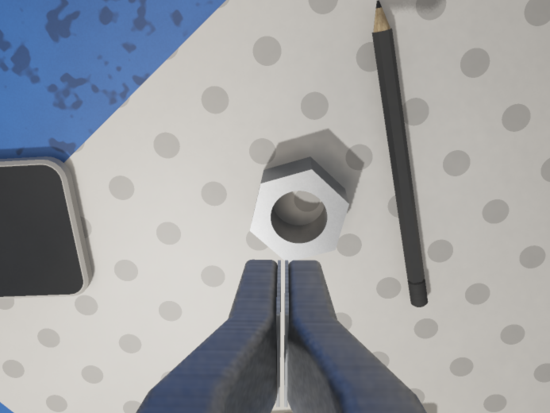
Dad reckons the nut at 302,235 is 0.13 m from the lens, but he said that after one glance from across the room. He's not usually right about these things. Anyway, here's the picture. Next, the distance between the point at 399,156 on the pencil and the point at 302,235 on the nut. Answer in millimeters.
55

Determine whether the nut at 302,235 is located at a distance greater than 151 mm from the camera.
yes

